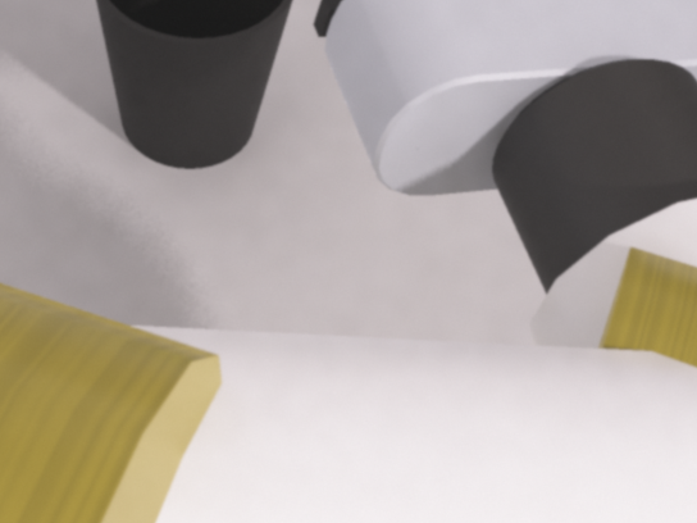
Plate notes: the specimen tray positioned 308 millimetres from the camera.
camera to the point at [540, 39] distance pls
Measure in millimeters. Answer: 498 millimetres
